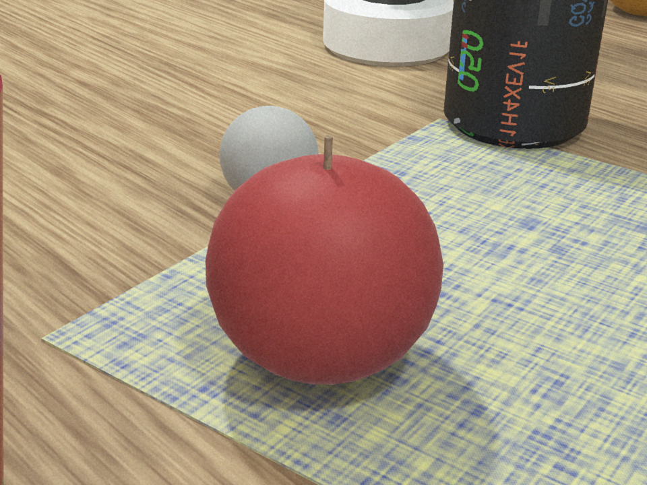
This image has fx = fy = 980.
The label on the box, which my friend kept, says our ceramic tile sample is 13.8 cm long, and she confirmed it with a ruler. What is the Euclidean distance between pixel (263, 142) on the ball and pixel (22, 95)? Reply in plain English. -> Estimated: 20.4 cm.
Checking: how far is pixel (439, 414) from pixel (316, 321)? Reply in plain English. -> It's about 5.5 cm.
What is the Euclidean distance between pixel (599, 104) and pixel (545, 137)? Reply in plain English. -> Around 9 cm, point to point.
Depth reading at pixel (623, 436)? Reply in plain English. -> Roughly 29.8 cm.
